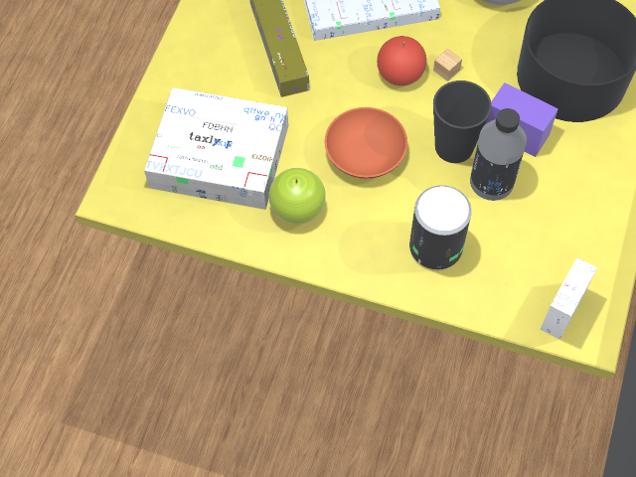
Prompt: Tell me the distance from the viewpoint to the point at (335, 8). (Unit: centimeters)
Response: 168 cm.

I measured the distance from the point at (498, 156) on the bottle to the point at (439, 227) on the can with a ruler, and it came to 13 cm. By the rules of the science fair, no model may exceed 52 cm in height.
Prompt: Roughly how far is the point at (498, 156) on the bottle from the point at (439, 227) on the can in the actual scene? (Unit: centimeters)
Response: 13 cm.

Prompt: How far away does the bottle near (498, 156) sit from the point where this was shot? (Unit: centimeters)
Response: 142 cm.

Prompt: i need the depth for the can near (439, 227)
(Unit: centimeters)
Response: 138 cm.

